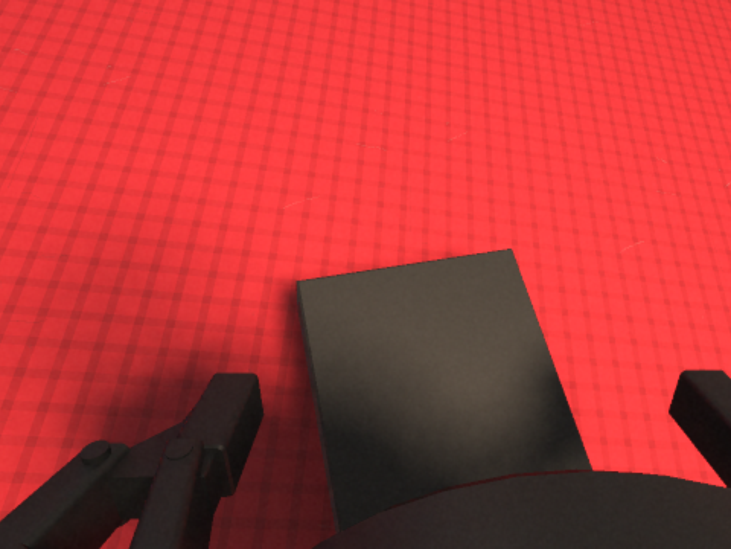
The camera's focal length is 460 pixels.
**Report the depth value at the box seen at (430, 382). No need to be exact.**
14 centimeters

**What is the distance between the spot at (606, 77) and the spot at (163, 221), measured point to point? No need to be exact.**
25 centimeters

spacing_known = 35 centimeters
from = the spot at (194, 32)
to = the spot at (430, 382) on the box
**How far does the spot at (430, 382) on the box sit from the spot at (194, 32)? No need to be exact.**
35 centimeters

